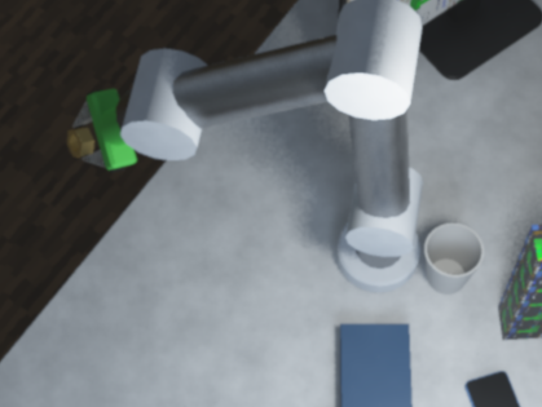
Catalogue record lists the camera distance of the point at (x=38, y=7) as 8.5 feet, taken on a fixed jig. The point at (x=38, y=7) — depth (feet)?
8.5 feet
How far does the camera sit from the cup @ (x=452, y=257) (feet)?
5 feet
